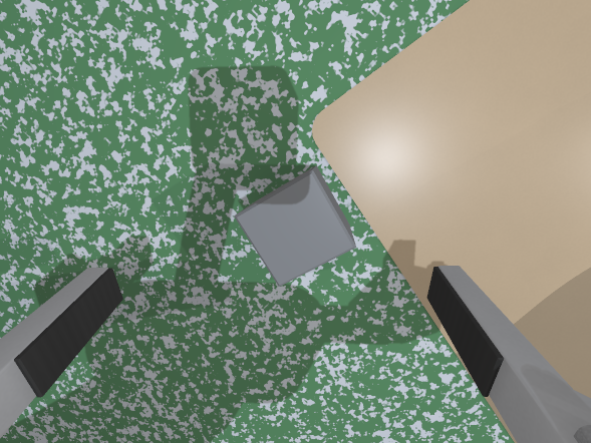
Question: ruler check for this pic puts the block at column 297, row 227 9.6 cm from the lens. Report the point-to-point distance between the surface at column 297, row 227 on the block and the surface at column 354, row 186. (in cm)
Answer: 4

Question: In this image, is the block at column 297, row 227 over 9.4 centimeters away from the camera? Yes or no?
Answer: yes

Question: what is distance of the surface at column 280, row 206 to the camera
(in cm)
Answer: 9.5

